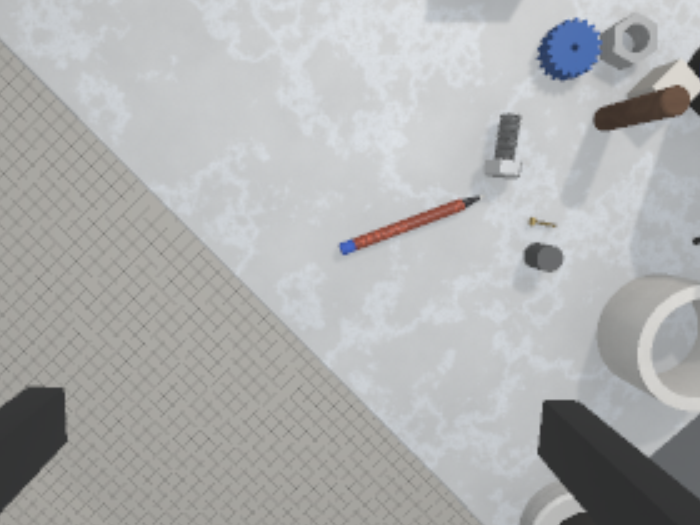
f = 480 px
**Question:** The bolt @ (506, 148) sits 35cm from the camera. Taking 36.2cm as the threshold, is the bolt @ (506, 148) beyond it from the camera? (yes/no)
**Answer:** No

